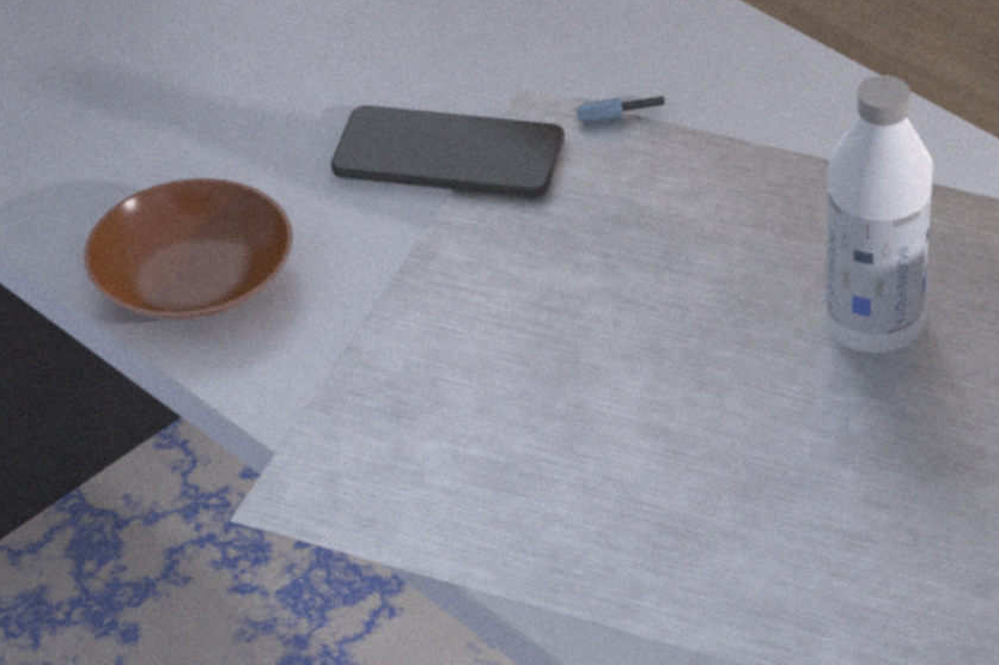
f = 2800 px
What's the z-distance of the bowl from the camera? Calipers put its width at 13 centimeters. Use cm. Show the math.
Physical size = 13.0 cm (from the question)
Edge pixels: (85, 249), (290, 249)
Apparent size = 290 − 85 = 205 px
Distance from the camera = focal length × physical size / apparent size = 2800 × 13.0 / 205 = 177.6 cm
